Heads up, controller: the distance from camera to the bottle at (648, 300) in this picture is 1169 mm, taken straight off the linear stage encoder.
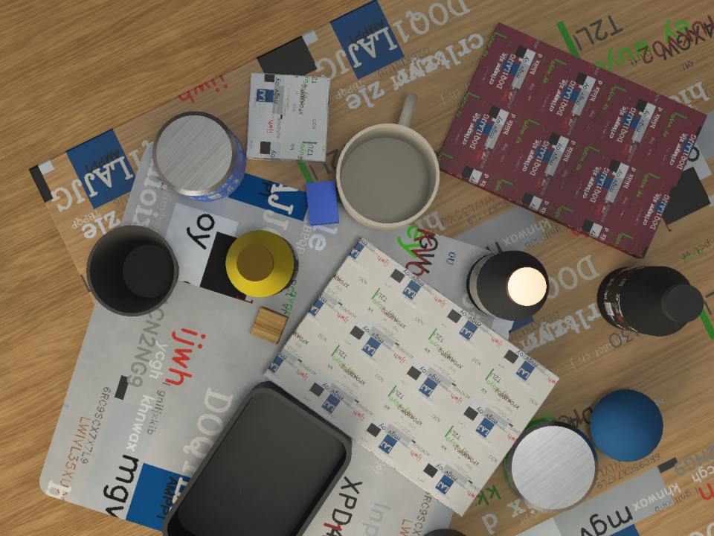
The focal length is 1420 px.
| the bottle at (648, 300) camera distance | 1169 mm. |
